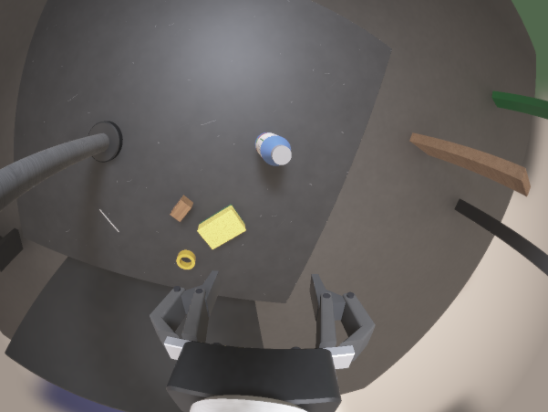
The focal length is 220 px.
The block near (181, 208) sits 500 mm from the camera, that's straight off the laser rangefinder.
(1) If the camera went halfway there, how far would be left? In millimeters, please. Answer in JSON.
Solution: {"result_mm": 250}
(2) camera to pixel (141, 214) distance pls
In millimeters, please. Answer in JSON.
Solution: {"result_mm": 519}
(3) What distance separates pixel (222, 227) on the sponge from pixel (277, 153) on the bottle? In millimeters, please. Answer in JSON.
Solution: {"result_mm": 257}
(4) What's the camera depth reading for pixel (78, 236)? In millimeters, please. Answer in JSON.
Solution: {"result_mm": 493}
